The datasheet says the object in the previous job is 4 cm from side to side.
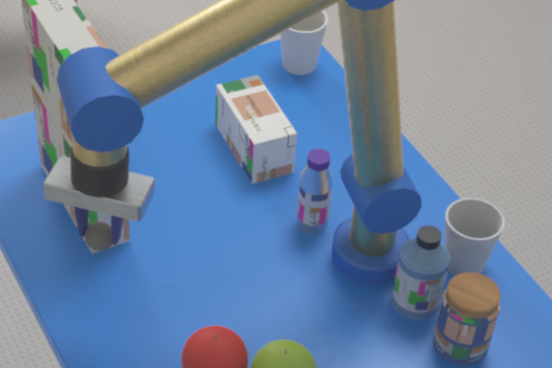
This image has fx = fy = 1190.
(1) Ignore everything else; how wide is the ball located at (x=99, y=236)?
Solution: approximately 3 cm
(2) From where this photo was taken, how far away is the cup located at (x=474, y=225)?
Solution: approximately 160 cm
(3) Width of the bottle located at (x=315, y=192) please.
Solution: approximately 4 cm
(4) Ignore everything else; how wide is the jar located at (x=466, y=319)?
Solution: approximately 7 cm
